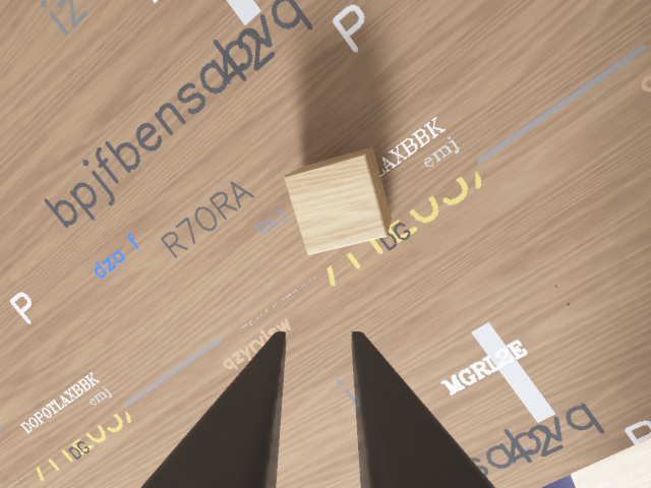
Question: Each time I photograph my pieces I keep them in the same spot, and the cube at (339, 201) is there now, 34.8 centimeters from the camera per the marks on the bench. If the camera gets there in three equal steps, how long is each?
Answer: That comes to 11.6 centimeters.

